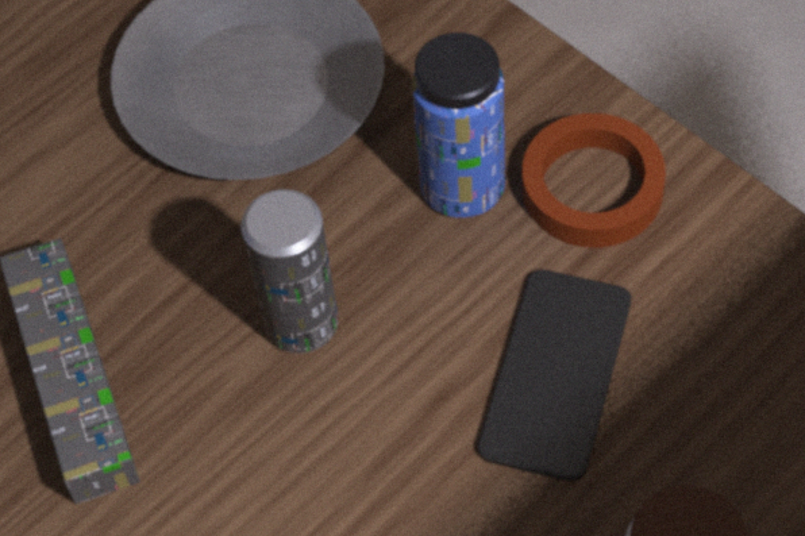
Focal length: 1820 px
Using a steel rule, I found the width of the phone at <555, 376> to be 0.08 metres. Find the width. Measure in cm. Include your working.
Actual span = 8.0 cm (given)
There's nothing to calculate: the width is 8.0 cm.
